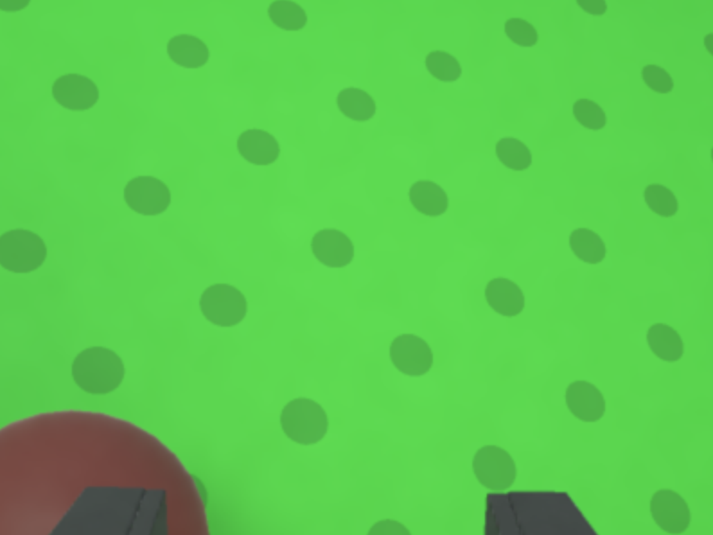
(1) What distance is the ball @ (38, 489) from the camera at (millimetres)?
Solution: 129
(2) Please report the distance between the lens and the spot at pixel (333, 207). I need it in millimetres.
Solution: 218
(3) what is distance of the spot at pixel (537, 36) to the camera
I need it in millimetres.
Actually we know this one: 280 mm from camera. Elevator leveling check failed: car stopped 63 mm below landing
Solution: 280
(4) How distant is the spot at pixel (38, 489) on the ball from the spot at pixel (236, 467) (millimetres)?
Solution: 61
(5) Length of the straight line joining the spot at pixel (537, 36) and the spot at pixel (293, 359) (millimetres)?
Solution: 128
